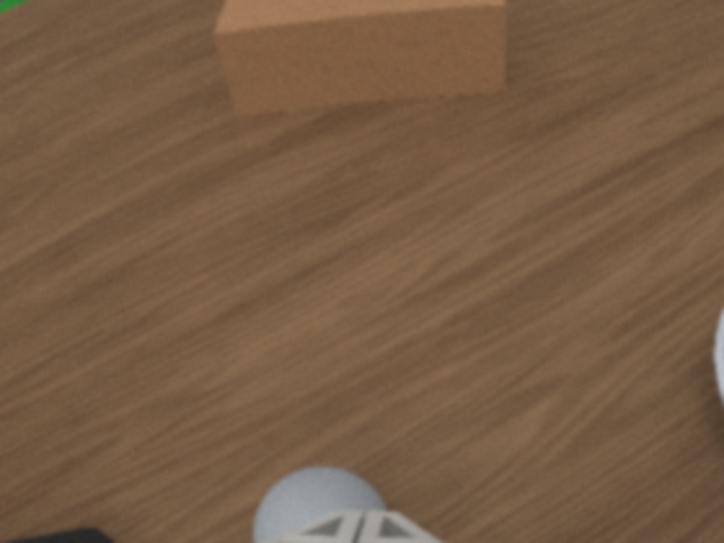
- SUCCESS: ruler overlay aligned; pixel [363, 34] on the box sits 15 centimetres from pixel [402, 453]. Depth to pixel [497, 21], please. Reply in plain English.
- It's 24 centimetres away.
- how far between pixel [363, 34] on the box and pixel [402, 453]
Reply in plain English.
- That's given as 15 centimetres.
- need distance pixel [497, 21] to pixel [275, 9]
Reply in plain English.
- Straight line: 8 centimetres.
